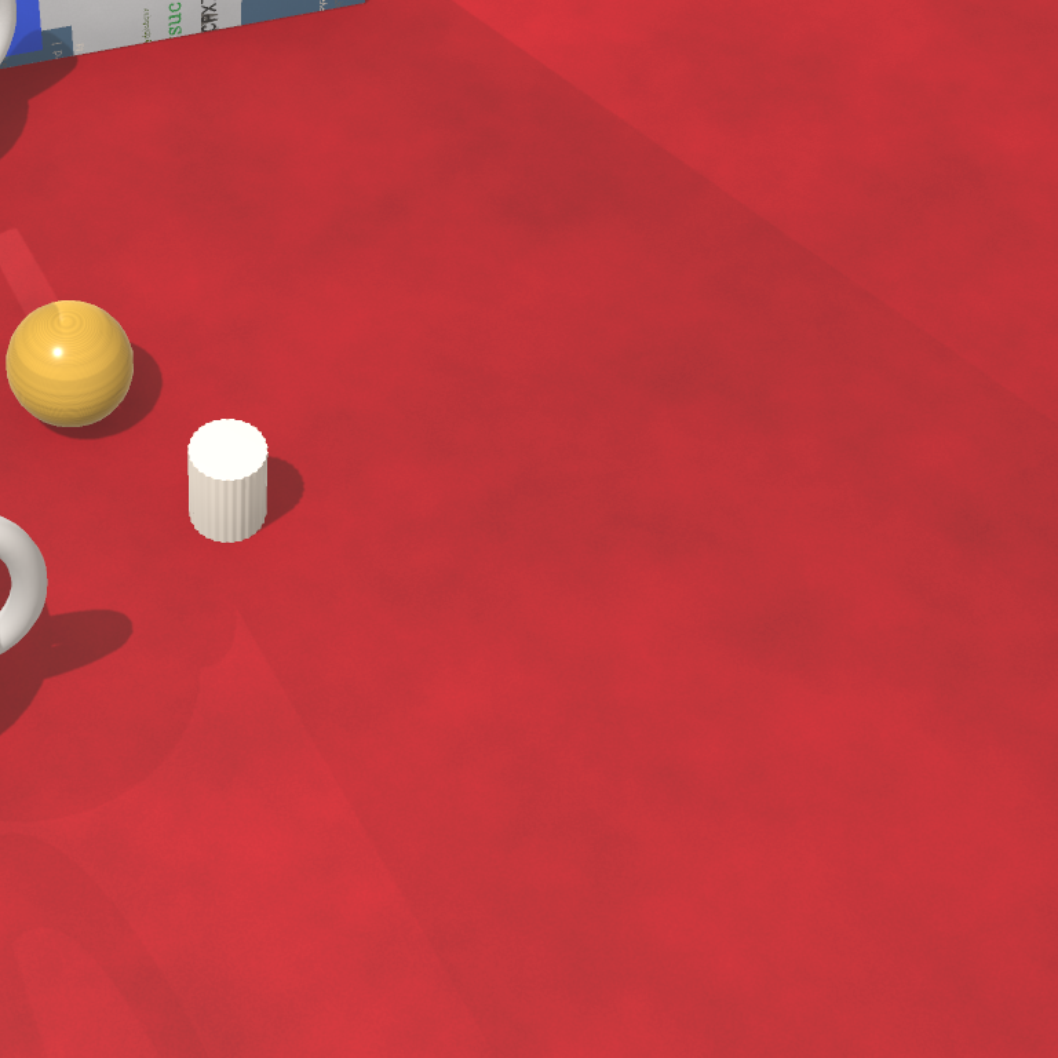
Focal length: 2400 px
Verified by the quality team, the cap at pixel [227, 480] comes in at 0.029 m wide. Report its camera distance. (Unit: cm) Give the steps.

Physical size ≈ 2.9 cm (given)
Opposite edges: (189, 480), (266, 480)
Size in pixels = 266 − 189 = 77 px
Distance from the camera = focal length × physical size ÷ size in pixels = 2400 × 2.9 ÷ 77 = 90.4 cm
